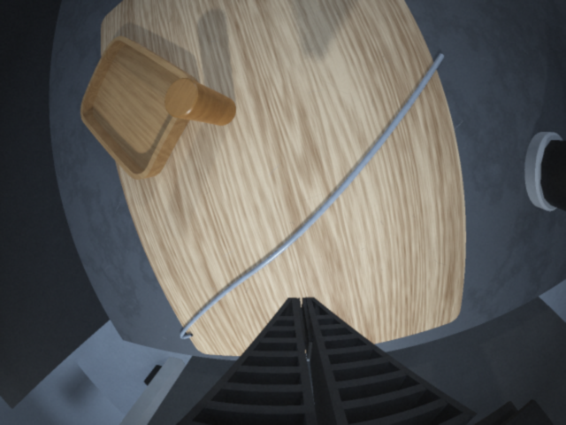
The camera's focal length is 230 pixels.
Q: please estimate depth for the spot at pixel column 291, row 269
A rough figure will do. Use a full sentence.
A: The depth of the spot at pixel column 291, row 269 is 22 cm.
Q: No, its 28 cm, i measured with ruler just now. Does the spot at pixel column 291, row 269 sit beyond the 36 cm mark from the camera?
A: nope
